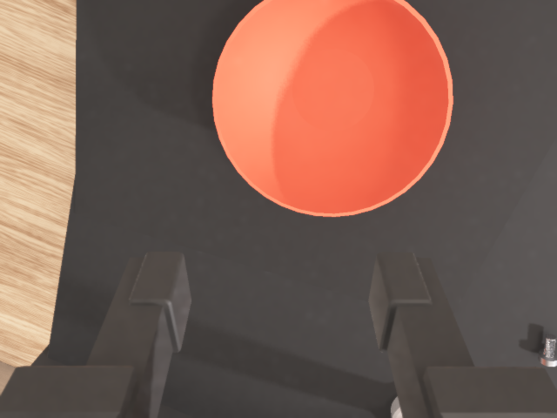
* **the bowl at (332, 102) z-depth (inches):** 16
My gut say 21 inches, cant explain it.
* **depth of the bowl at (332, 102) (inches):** 16
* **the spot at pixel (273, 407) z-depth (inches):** 24
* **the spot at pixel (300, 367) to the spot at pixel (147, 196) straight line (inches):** 11
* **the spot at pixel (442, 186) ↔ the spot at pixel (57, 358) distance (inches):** 23
